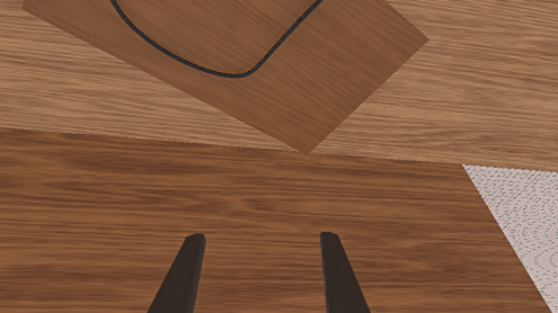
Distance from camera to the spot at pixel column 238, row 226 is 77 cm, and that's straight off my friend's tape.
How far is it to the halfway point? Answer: 38.5 cm
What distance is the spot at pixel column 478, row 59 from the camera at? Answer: 38.7 cm
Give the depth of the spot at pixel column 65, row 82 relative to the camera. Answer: 38.7 cm
